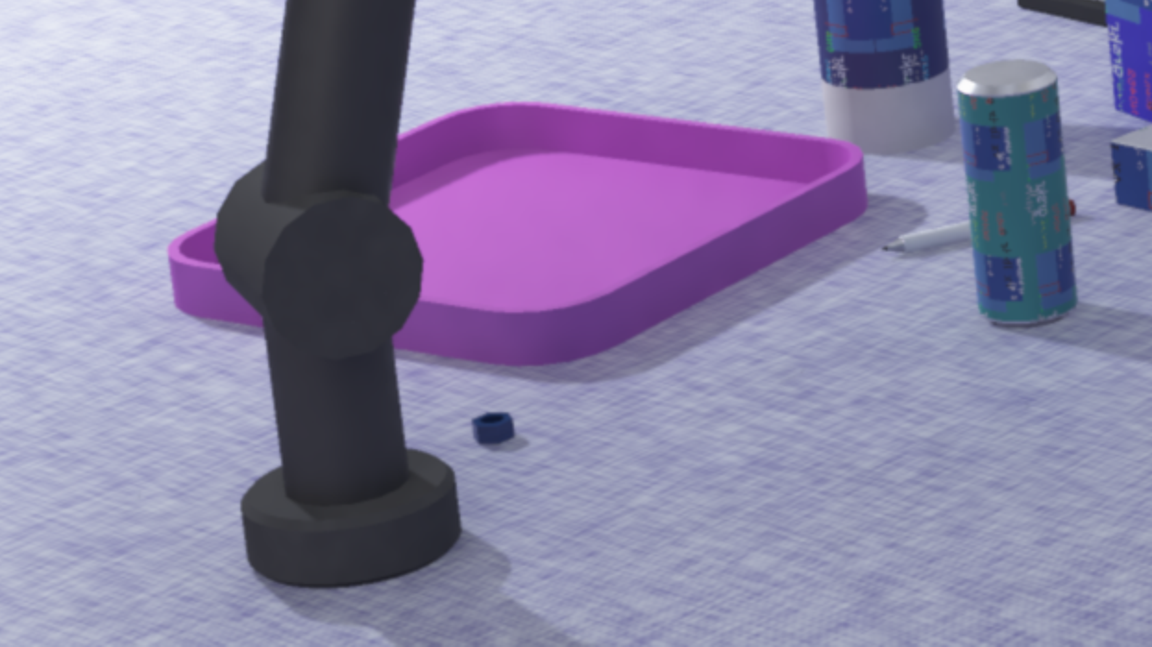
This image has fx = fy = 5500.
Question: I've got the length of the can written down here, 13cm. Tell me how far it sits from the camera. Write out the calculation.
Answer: Actual span = 13.0 cm, as given
Endpoints: (1005, 62), (1029, 327)
Span in pixels = sqrt((1029 - 1005)^2 + (327 - 62)^2) = 266 px
Depth = focal length * actual span / span in pixels = 5500 * 13.0 / 266 = 268.8 cm
